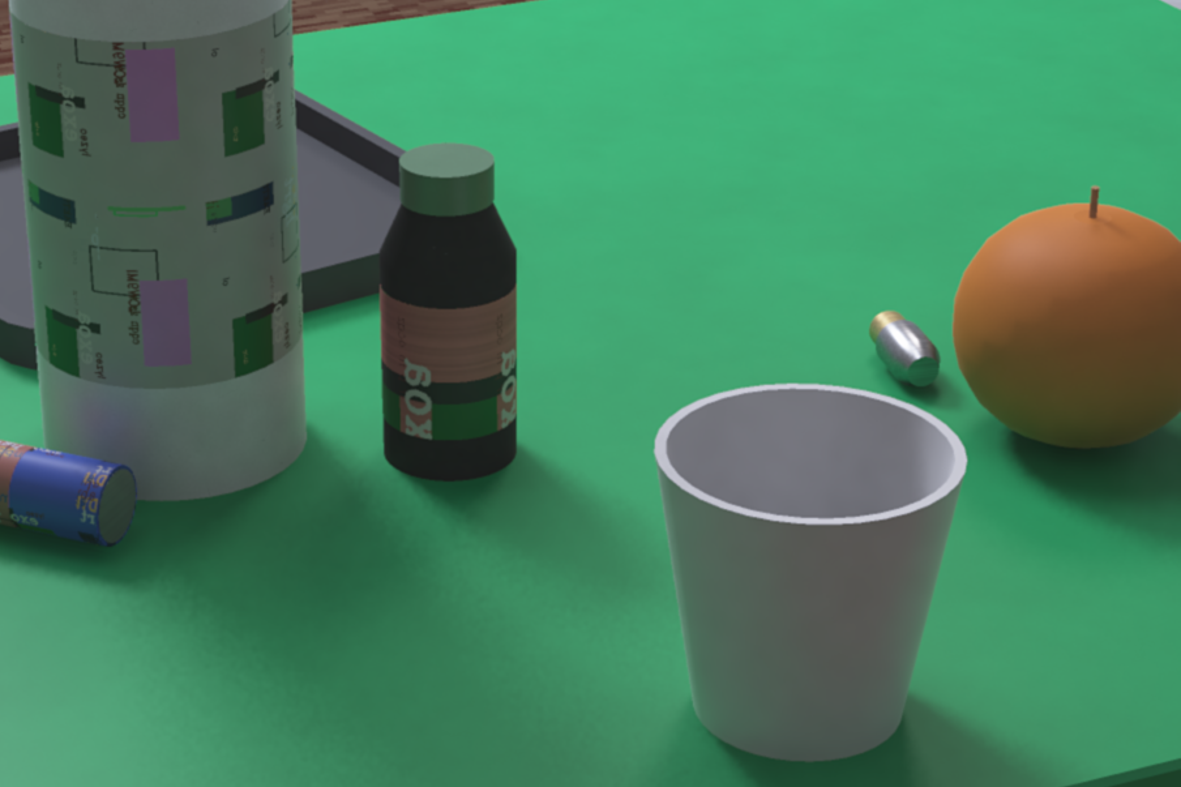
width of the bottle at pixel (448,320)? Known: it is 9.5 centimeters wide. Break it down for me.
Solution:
Physical size = 9.5 cm (from the question)
So the width is 9.5 cm.
